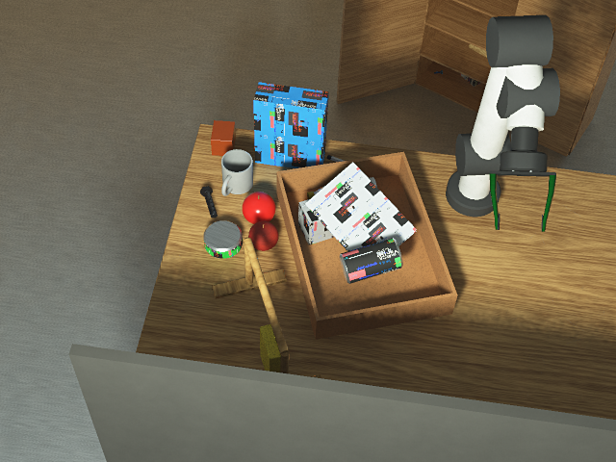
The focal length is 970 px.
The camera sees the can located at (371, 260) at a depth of 2 m.
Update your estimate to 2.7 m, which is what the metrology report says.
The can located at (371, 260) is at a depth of 2.7 m.
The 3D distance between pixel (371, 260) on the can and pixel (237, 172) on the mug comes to 0.53 m.
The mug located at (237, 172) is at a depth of 2.95 m.
